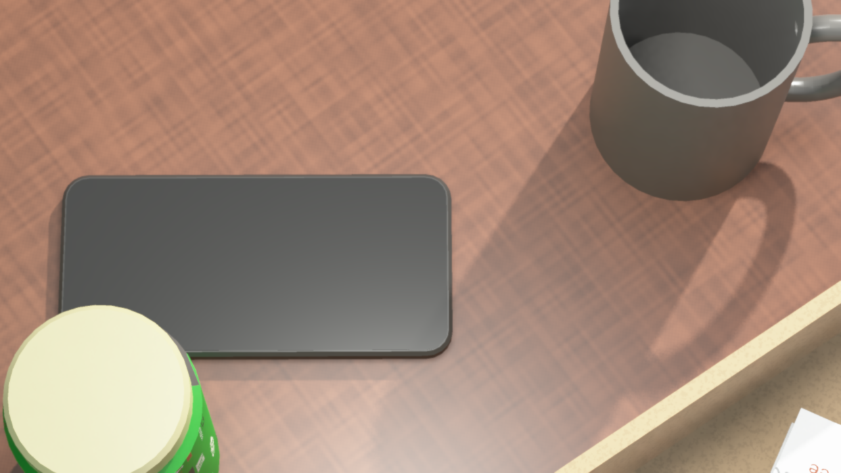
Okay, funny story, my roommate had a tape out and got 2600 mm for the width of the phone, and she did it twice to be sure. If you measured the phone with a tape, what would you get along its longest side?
153 mm
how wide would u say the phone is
Roughly 74 mm. The 2600 mm figure must have the wrong number or unit.
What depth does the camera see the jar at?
899 mm
